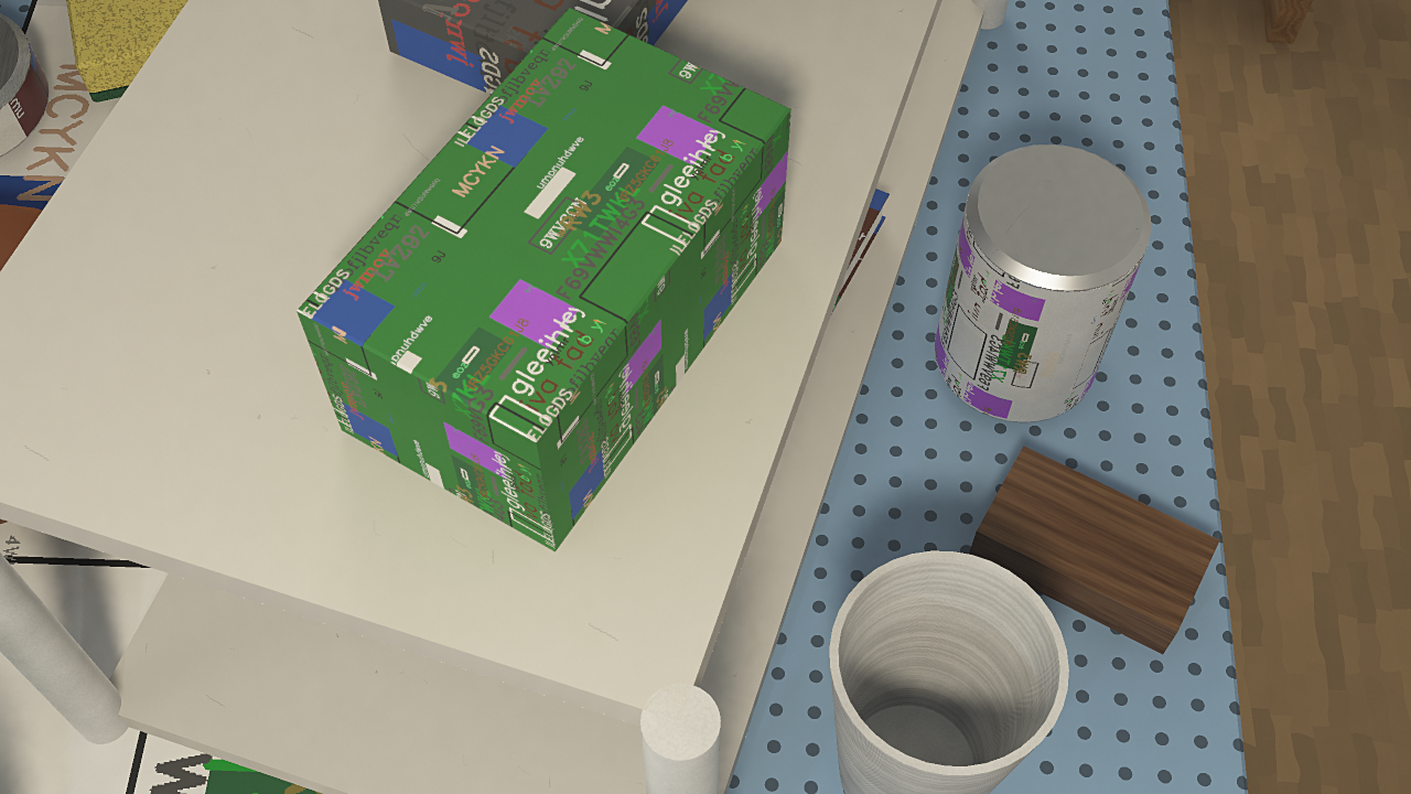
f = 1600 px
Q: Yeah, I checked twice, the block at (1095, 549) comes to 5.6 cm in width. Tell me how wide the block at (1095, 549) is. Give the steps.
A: Physical size ≈ 5.6 cm (as stated)
There's nothing to calculate: the width is 5.6 cm.
